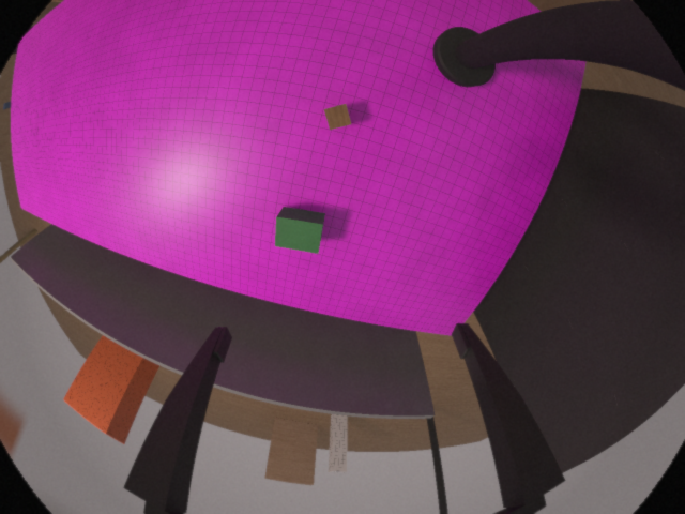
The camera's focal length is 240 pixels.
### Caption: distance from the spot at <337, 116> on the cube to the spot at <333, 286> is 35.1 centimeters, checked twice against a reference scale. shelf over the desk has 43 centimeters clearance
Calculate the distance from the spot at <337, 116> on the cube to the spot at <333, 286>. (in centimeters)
35.1 centimeters

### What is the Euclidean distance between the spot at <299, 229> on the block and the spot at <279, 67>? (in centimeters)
28.4 centimeters

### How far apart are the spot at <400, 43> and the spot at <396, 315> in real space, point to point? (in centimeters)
58.1 centimeters

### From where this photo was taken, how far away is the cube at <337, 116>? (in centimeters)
31.9 centimeters

